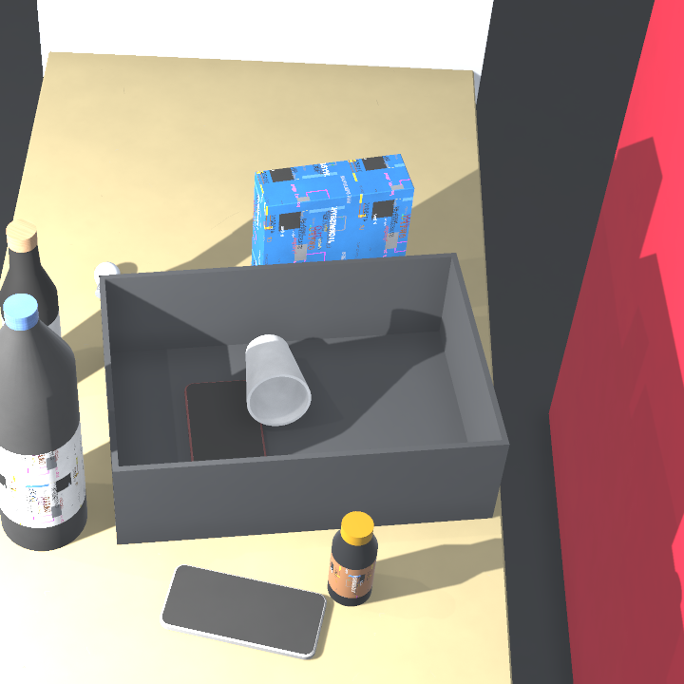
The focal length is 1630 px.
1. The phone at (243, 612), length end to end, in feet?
0.5 ft
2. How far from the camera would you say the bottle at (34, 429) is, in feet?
4.9 ft
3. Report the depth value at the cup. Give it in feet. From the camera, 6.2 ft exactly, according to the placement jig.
6.2 ft
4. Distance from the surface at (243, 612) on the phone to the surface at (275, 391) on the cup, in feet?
1 ft
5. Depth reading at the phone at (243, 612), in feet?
5.6 ft
